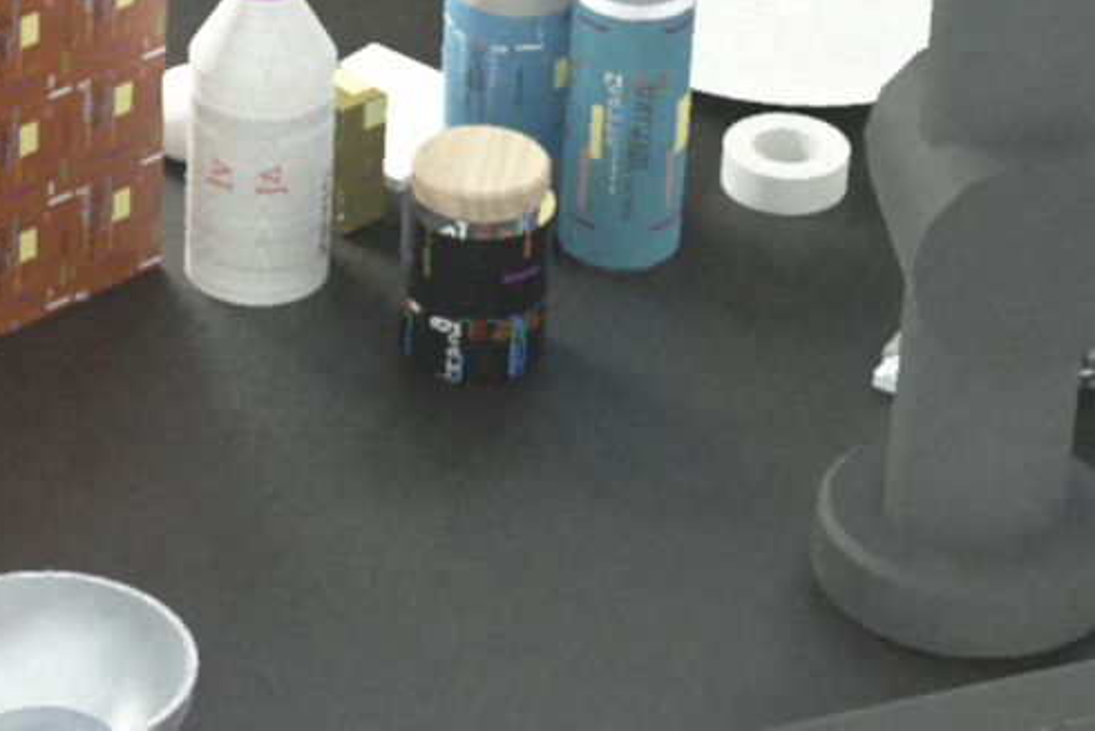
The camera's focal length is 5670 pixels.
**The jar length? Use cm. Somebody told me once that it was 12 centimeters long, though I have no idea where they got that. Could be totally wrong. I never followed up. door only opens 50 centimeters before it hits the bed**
11 centimeters

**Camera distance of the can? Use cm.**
244 centimeters

